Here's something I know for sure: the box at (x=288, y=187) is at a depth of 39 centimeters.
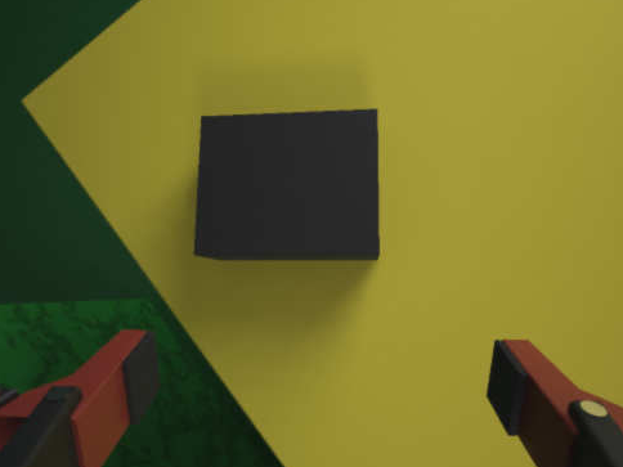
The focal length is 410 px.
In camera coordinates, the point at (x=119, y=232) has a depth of 48.6 centimeters.
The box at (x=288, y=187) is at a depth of 39 centimeters.
